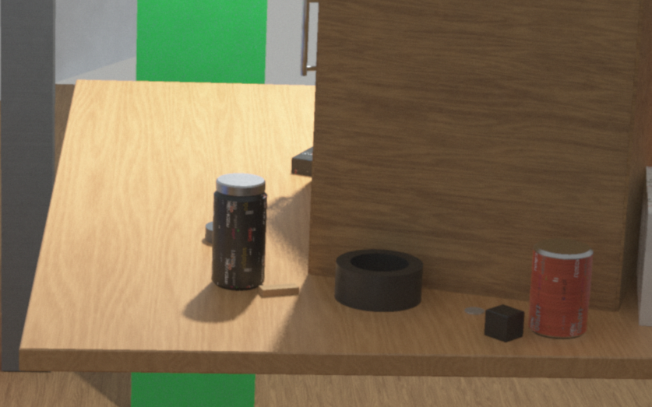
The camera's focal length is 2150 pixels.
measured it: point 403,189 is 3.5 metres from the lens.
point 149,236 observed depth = 3.75 metres.
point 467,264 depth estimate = 3.5 metres.
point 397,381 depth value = 6.11 metres.
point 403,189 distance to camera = 3.5 metres.
